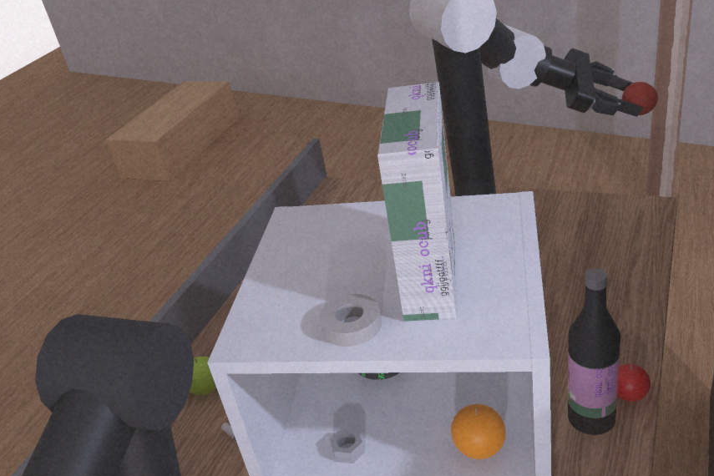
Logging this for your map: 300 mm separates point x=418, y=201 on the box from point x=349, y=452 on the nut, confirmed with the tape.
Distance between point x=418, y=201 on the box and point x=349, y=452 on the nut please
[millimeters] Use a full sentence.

The segment joining point x=418, y=201 on the box and point x=349, y=452 on the nut has a length of 300 mm.

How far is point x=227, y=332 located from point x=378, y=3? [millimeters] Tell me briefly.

Between point x=227, y=332 and point x=378, y=3, the distance is 2502 mm.

